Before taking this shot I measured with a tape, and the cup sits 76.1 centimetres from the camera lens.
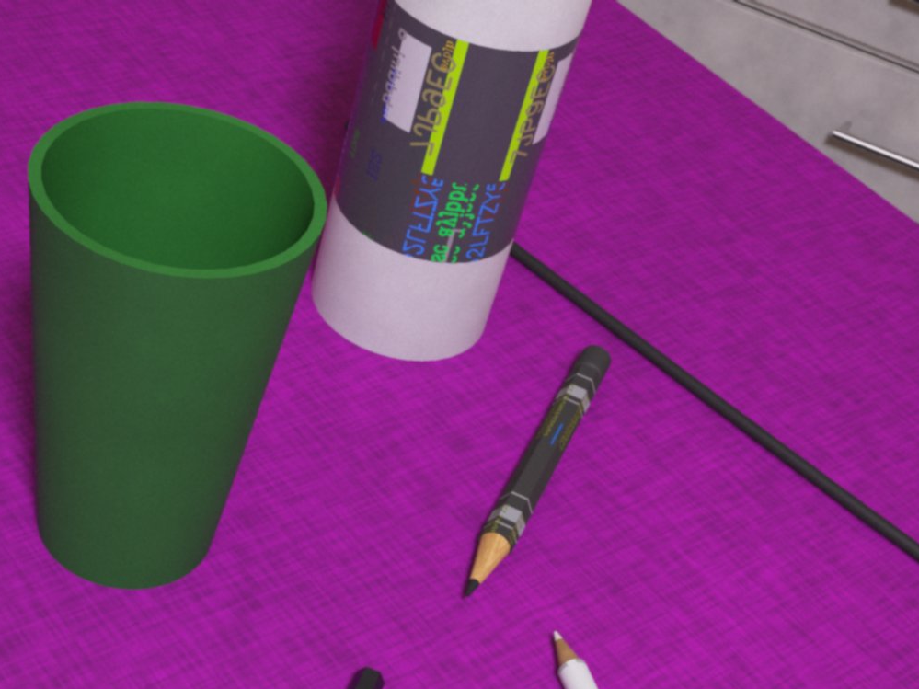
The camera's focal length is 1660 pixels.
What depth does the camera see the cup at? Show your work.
Distance ≈ 76.1 cm, as given
So the depth is 76.1 cm.
